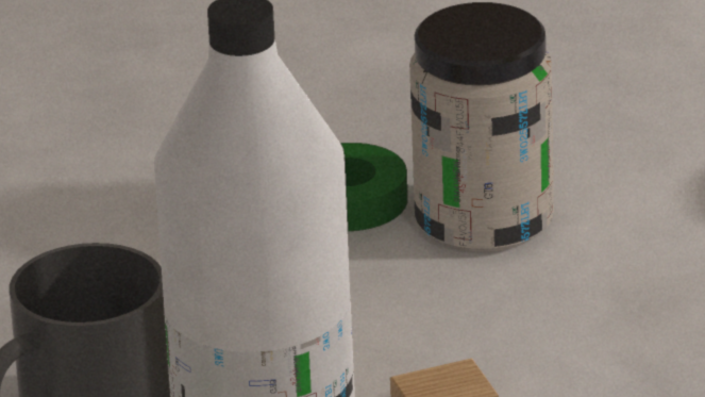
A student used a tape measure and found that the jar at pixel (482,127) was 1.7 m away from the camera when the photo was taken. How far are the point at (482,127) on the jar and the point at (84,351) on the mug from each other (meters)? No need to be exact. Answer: Approximately 0.2 m
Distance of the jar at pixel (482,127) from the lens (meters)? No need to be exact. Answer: 1.7 m
